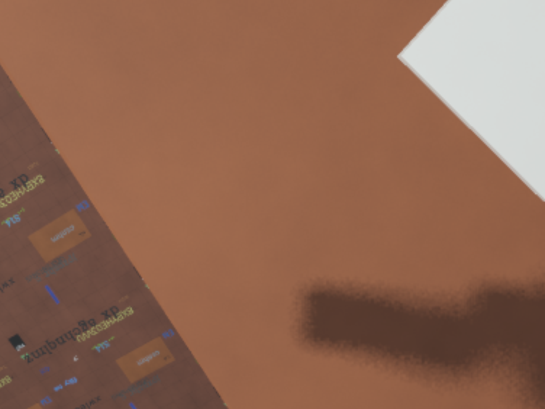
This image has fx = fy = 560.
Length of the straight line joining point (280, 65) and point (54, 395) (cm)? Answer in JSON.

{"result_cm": 108.7}

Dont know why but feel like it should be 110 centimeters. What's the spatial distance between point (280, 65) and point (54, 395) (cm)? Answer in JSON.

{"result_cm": 108.7}

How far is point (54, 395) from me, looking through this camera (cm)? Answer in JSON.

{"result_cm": 108.6}

